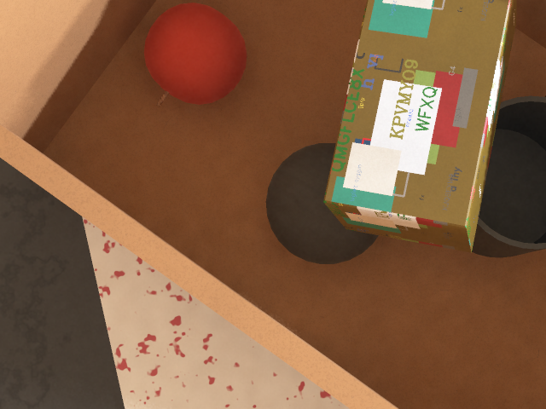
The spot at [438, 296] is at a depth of 26.8 inches.
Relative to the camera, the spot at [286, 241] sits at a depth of 25 inches.
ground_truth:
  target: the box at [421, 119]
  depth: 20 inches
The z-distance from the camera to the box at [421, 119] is 20 inches.
